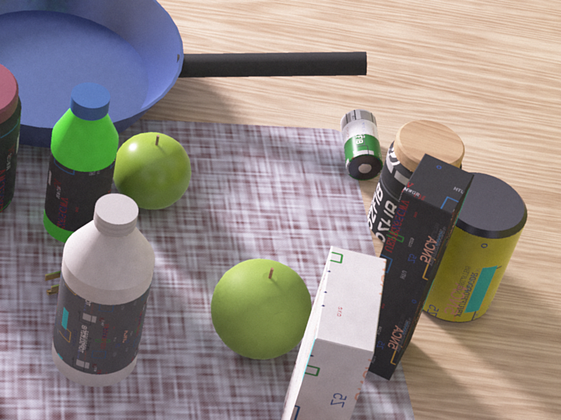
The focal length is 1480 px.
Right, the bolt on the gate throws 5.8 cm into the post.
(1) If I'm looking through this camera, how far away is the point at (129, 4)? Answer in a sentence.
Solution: The depth is 140.2 cm.
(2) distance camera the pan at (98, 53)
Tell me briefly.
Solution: About 138.3 cm from the camera.
